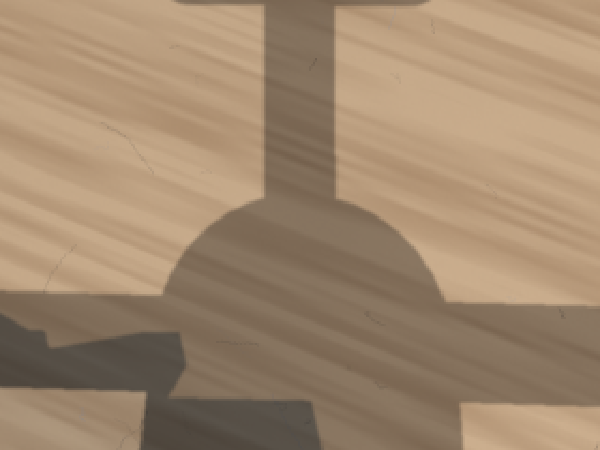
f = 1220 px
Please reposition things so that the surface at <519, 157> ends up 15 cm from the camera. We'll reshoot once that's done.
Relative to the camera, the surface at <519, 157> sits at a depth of 26.1 cm.
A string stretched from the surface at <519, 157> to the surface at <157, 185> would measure 7.9 cm.
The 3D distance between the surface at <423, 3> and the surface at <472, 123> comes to 2.9 cm.
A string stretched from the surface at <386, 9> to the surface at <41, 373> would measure 11 cm.
